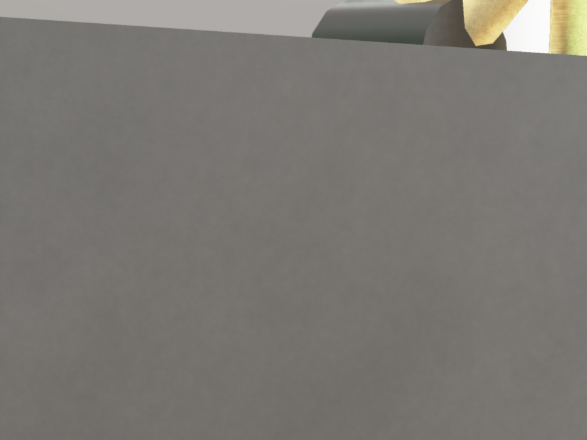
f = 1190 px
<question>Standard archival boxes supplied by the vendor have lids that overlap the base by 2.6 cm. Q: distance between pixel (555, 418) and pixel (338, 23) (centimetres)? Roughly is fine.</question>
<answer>44 cm</answer>
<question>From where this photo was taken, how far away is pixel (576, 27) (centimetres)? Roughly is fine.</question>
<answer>87 cm</answer>
